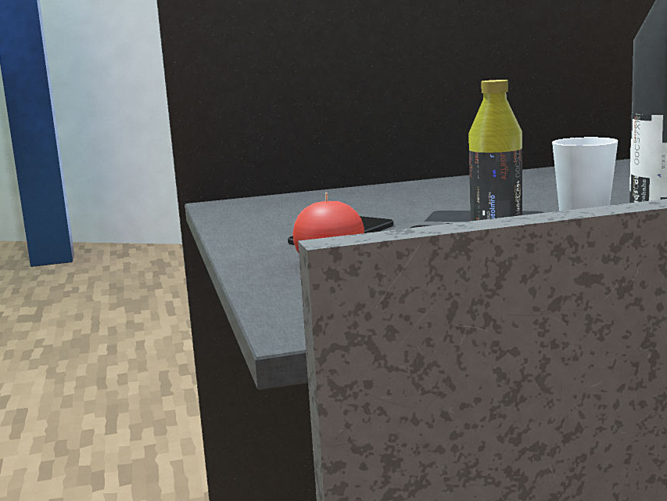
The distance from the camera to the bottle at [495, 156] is 38.5 in.
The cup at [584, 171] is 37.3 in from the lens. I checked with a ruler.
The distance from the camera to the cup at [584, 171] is 37.3 in.
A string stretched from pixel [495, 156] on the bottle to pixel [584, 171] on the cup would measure 4.3 in.
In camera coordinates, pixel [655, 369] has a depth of 16.5 in.
